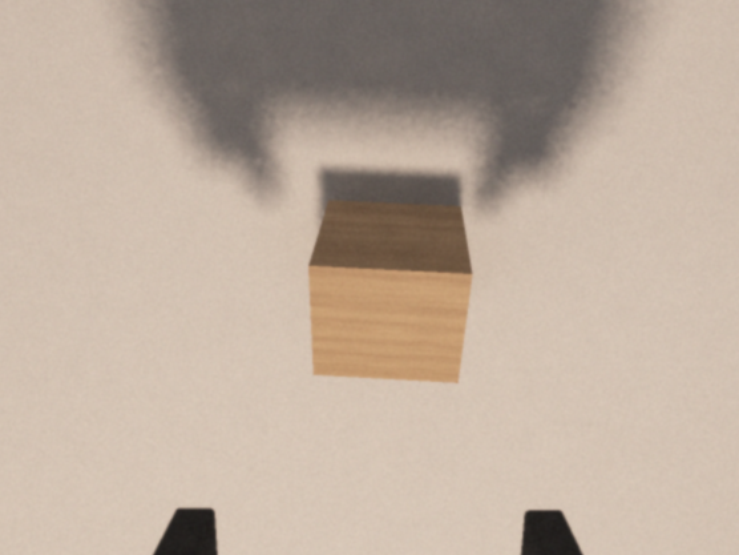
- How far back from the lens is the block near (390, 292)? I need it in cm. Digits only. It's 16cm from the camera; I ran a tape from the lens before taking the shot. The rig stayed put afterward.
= 16
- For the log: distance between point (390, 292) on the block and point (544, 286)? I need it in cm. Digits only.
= 7.5
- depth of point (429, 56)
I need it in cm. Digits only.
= 16.6
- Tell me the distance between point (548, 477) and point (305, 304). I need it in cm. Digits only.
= 14.3
